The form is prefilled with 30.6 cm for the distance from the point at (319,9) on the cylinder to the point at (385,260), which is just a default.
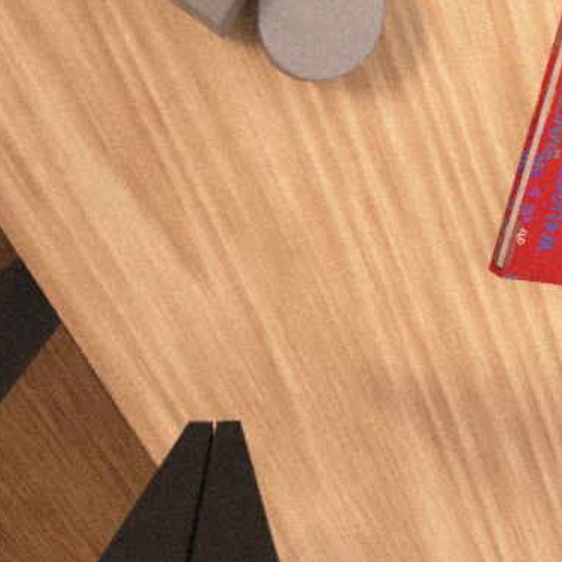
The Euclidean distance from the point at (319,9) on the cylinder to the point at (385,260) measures 8.4 cm.
